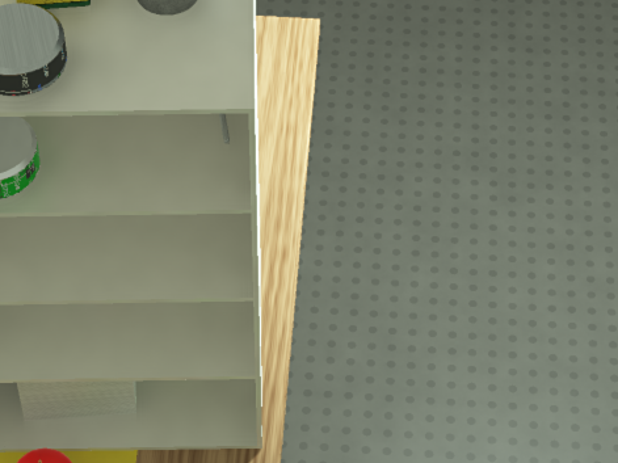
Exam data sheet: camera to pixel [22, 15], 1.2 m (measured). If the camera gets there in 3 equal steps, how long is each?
0.4 m

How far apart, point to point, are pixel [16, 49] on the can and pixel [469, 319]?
1.2 m

